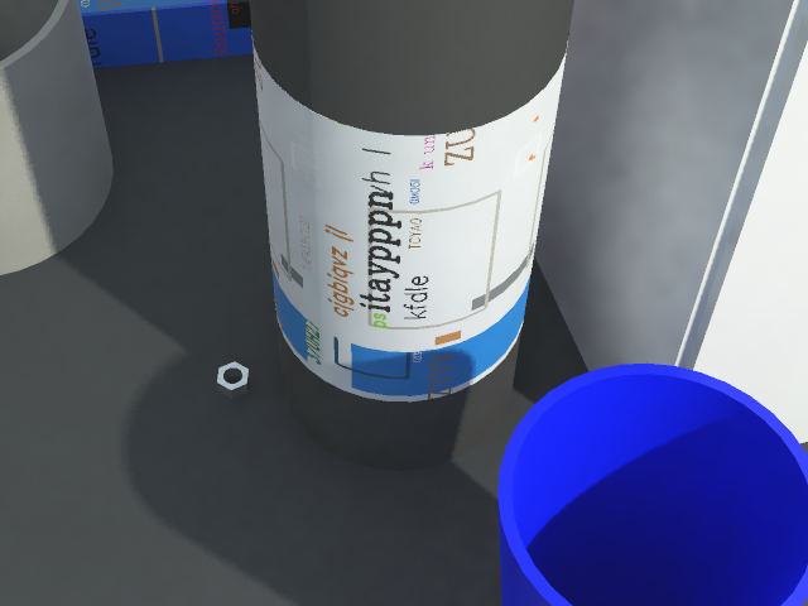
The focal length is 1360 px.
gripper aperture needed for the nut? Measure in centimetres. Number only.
1
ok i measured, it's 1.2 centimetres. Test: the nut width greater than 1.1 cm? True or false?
True.
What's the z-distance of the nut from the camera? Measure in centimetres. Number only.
52.4
